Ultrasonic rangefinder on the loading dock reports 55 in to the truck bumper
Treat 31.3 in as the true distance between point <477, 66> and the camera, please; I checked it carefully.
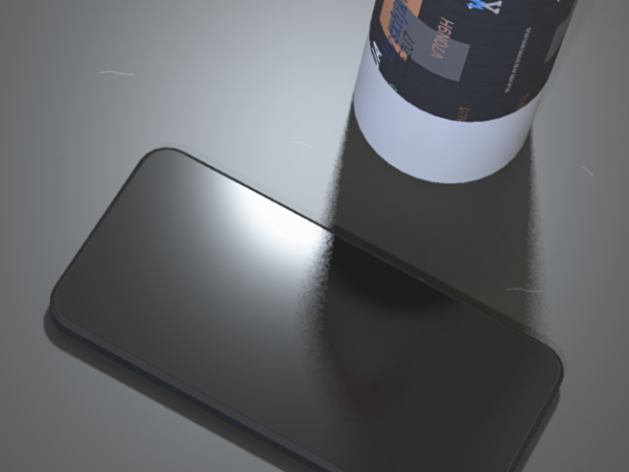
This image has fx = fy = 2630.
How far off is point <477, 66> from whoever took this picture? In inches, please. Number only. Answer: 31.3
